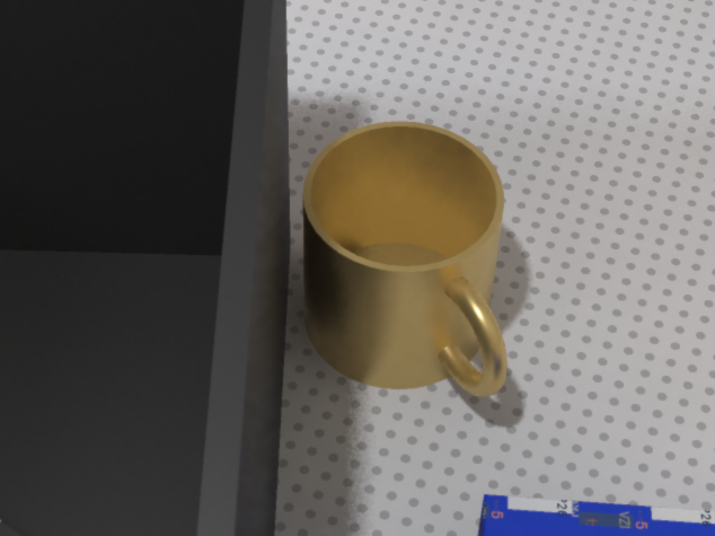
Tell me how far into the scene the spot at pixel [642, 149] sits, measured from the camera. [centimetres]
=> 79.8 centimeters
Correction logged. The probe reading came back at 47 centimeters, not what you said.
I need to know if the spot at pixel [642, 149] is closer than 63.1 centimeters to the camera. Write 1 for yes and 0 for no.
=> 1
